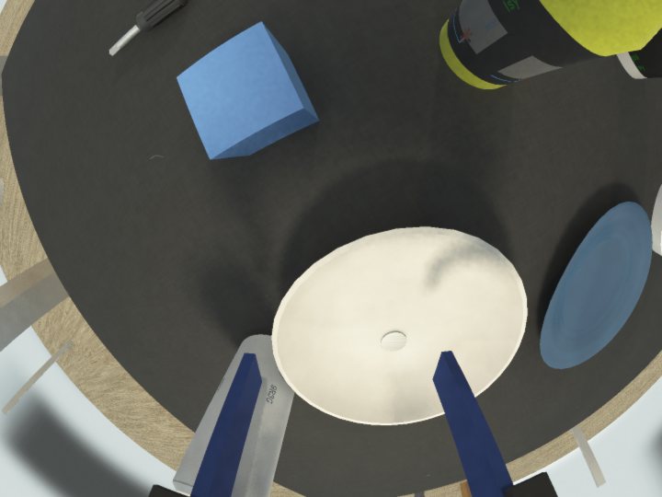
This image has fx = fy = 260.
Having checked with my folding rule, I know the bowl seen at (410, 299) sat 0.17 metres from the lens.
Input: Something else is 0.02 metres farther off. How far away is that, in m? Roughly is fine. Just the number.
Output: 0.19
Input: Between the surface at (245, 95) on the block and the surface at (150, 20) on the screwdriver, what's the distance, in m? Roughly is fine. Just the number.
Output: 0.13
